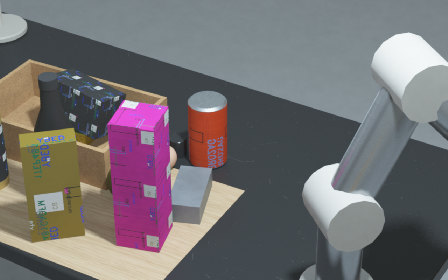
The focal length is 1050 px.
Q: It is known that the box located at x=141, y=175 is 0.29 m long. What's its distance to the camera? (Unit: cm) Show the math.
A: True size: about 29.0 cm (as stated)
Edge pixels: (137, 102), (142, 250)
Size in the image = sqrt((142 - 137)^2 + (250 - 102)^2) = 148 px
Depth = focal length * true size / size in the image = 1050 * 29.0 / 148 = 205.7 cm
